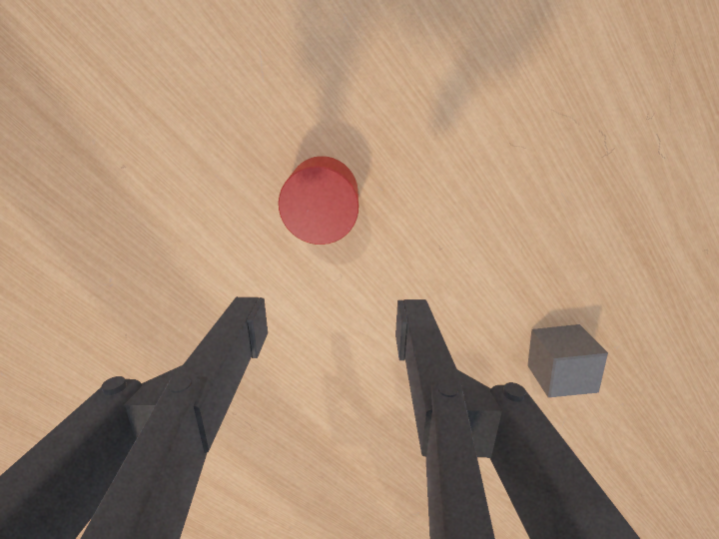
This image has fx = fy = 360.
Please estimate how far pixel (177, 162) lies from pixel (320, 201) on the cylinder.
0.091 m
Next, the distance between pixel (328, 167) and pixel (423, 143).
0.062 m
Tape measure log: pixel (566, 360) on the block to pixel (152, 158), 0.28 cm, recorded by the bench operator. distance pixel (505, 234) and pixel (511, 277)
0.033 m
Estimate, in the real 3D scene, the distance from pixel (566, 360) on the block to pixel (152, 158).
0.28 cm can't be right. It looks like about 0.28 m.
